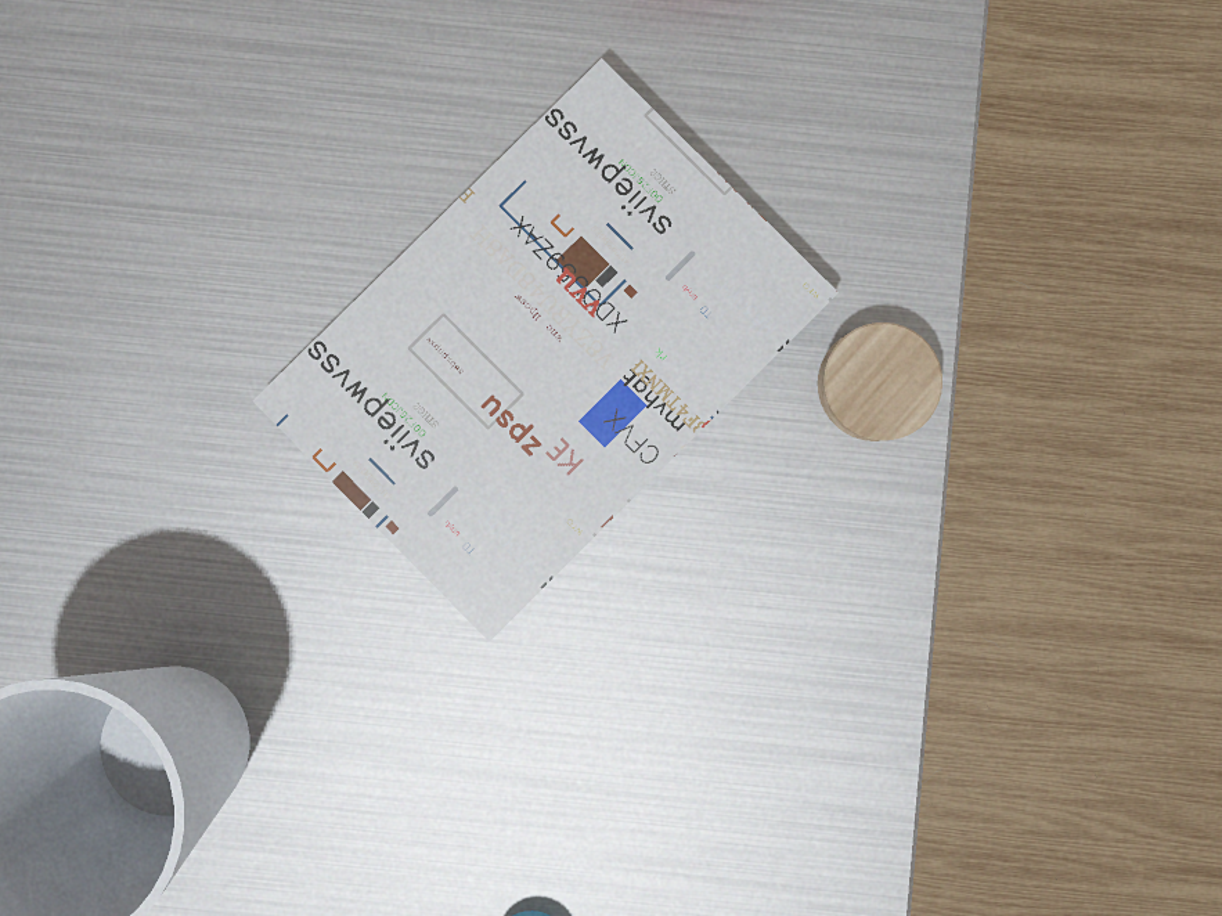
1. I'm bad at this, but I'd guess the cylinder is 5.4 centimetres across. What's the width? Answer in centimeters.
about 4.5 centimetres
